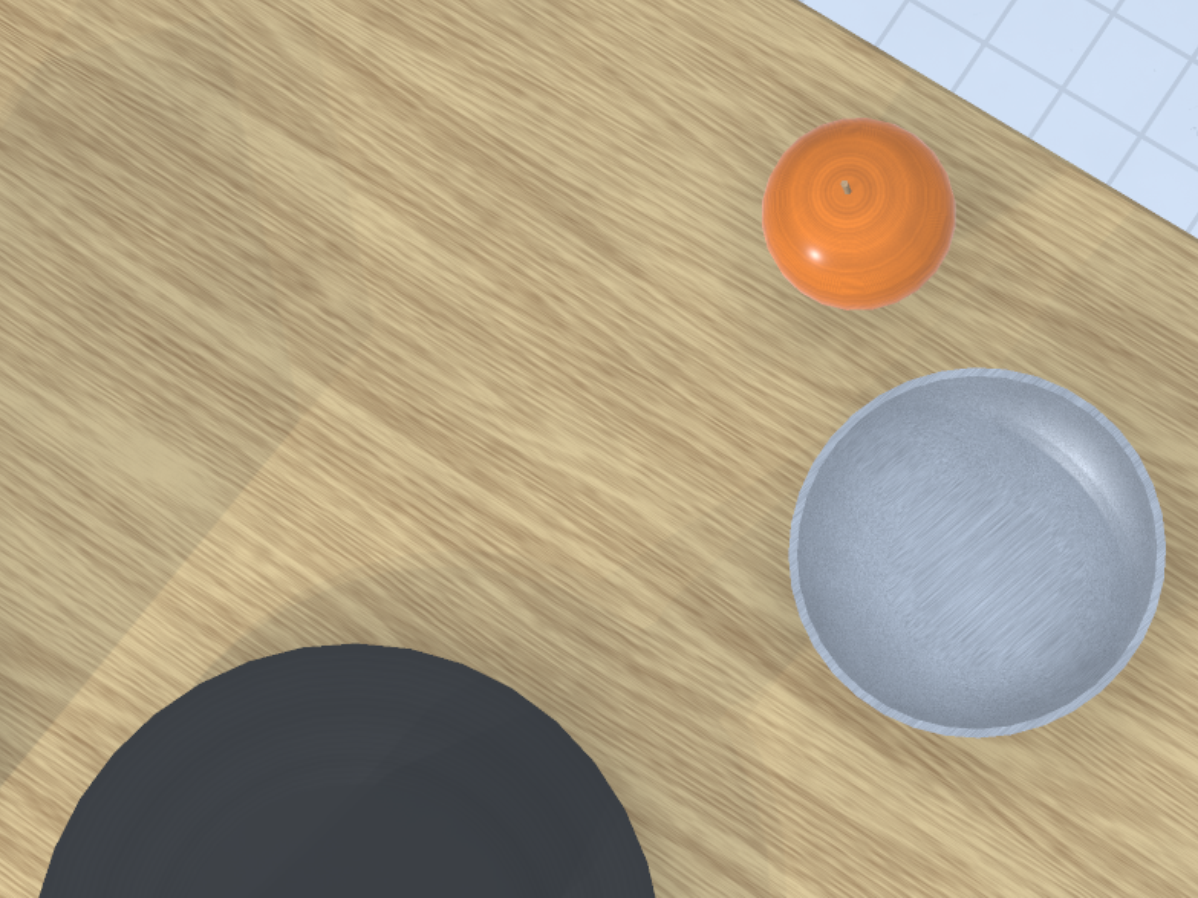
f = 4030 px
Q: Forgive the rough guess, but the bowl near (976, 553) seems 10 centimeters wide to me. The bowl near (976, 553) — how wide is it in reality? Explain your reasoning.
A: Distance ≈ 140.3 cm
Edge pixels: (845, 684), (1108, 421)
Size in pixels = √((1108 - 845)² + (684 - 421)²) = 372 px
Physical size = distance · size in pixels / focal length = 140.3 · 372 / 4030 = 13.0 cm
